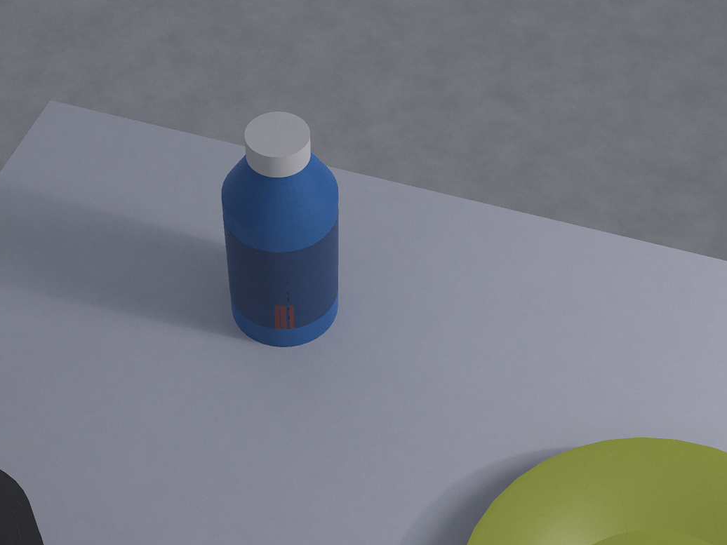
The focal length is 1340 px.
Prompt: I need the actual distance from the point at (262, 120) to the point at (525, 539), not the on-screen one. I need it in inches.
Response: 8.9

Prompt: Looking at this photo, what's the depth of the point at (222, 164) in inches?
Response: 30.3

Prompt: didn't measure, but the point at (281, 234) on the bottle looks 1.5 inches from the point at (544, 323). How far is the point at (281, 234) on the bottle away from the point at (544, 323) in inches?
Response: 6.3

